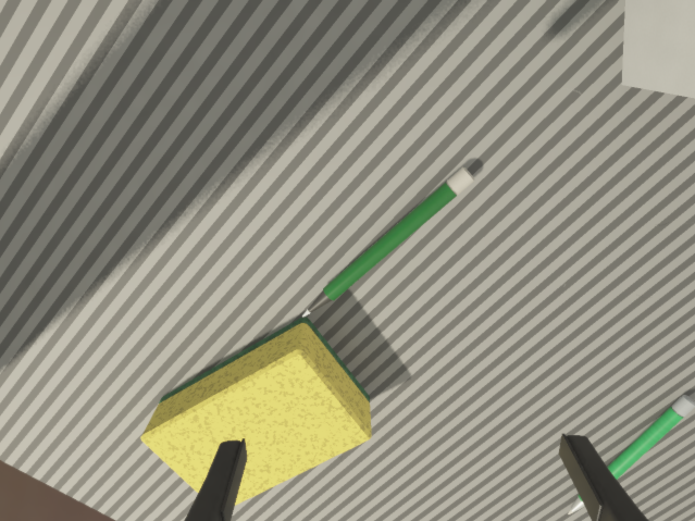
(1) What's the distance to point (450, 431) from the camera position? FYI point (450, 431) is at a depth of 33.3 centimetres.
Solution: 33.3 centimetres.
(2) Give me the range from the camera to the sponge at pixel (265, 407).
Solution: 27.9 centimetres.
